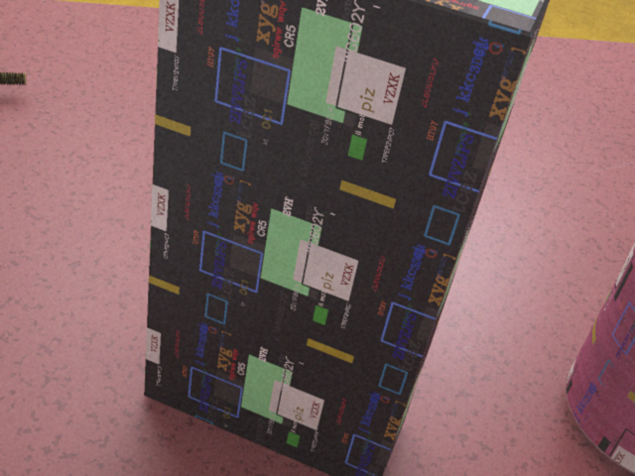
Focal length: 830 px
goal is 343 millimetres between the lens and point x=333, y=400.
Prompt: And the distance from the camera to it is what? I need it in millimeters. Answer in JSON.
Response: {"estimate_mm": 283}

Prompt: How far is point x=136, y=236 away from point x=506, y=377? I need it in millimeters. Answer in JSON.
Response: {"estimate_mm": 183}

